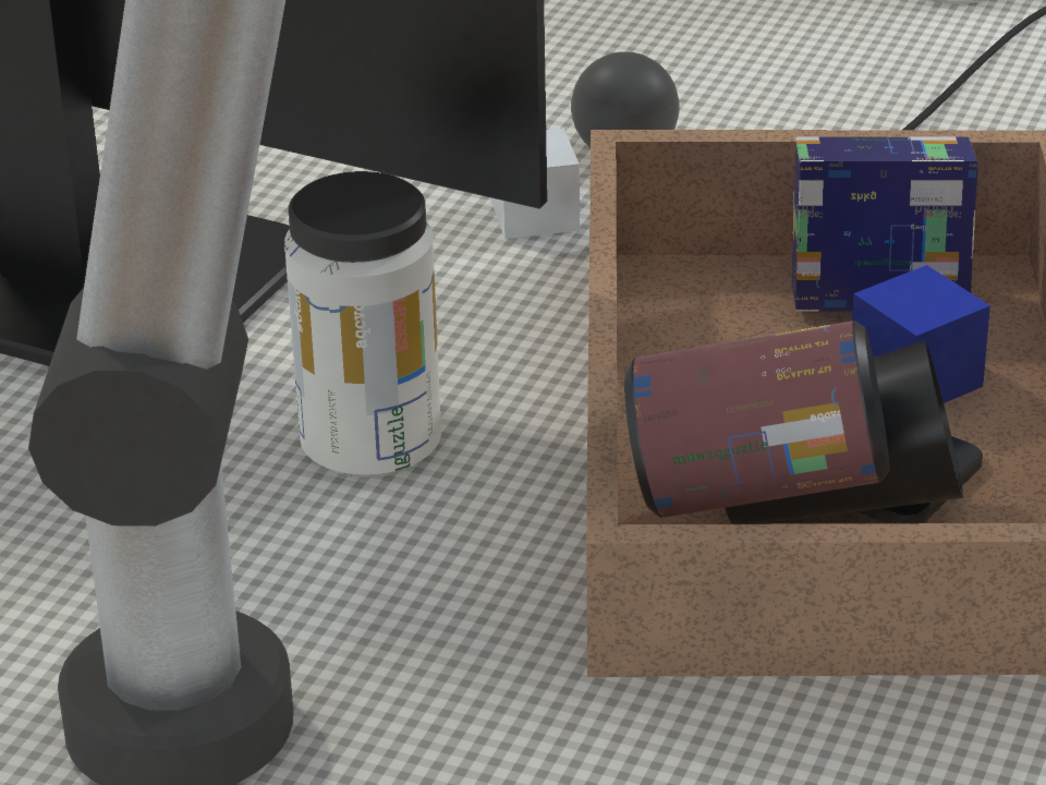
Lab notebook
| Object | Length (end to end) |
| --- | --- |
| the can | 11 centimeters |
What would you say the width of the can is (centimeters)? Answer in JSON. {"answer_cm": 7}
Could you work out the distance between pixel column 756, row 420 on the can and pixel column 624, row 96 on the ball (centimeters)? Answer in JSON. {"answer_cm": 42}
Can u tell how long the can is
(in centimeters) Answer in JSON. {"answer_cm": 11}
